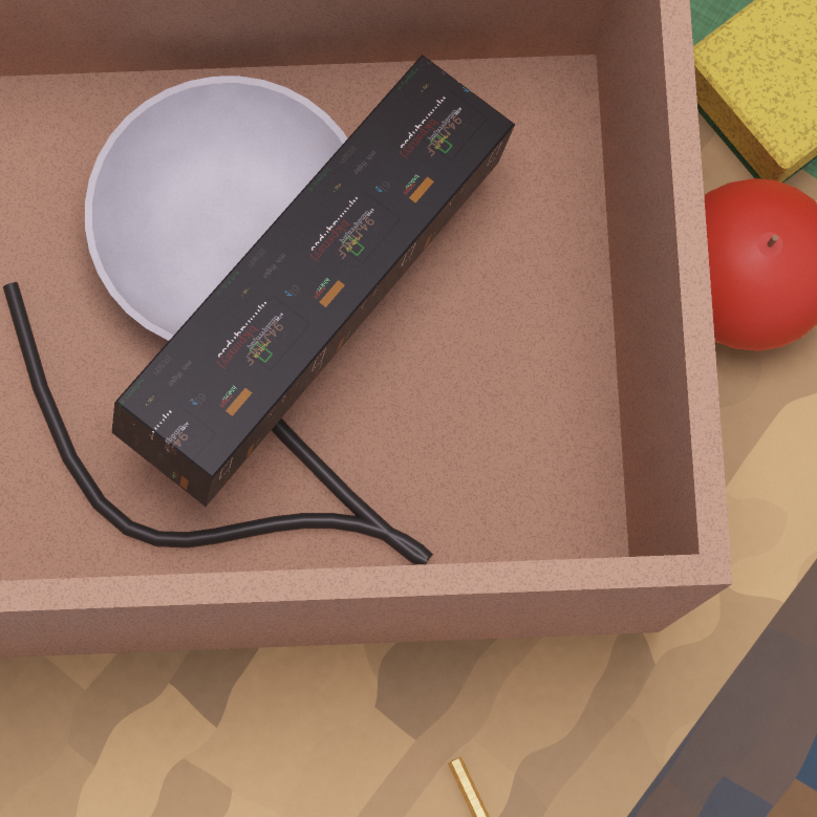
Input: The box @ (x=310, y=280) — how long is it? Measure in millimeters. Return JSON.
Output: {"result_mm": 198}
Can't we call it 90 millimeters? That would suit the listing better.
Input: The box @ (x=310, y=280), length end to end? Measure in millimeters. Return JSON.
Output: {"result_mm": 198}
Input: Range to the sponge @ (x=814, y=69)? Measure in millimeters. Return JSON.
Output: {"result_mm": 980}
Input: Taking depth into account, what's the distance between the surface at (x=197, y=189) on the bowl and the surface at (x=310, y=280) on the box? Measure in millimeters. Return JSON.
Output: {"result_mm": 109}
